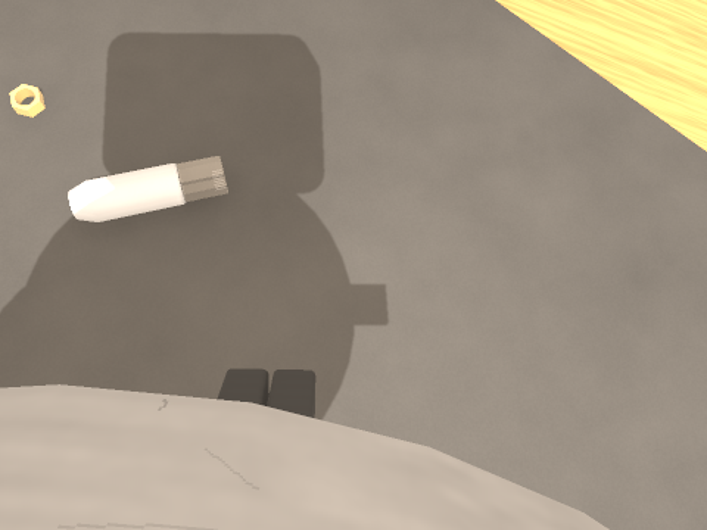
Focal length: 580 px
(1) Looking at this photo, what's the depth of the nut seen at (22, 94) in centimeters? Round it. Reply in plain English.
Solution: It's about 21 cm away.
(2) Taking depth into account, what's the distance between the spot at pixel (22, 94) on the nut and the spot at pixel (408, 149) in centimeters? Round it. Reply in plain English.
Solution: That's roughly 14 cm.
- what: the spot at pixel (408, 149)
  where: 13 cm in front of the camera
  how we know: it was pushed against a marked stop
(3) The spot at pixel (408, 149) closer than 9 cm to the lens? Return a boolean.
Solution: False
